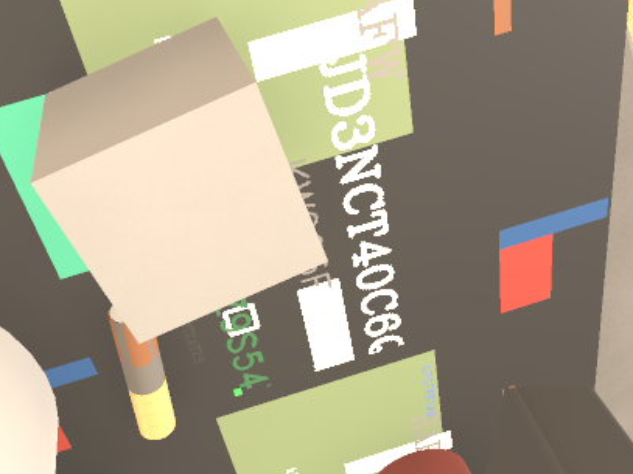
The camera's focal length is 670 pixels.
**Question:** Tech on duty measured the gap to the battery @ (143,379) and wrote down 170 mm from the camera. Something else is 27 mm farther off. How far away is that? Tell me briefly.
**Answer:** That comes to 197 mm.

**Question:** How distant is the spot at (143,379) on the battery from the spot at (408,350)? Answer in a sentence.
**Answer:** The straight-line distance between the spot at (143,379) on the battery and the spot at (408,350) is 80 mm.

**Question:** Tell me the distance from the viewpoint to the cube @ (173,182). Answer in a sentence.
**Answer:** The distance between the lens and the cube @ (173,182) is 109 mm.

